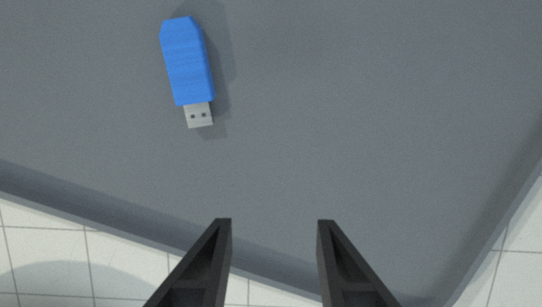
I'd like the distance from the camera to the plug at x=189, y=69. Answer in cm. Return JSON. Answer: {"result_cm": 20}
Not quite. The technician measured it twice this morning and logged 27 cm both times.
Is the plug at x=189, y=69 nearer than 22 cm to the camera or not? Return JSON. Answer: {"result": false}
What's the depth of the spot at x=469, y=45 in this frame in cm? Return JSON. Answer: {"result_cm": 27}
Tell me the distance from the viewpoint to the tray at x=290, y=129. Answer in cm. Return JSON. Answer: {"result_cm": 30}
